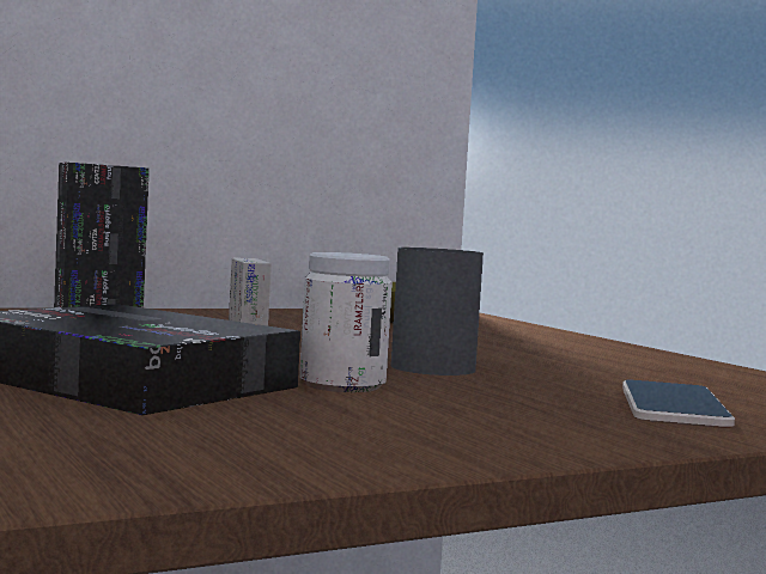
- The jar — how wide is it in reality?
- Around 6.7 centimeters
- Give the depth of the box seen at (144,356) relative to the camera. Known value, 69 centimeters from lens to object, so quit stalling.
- 69 centimeters
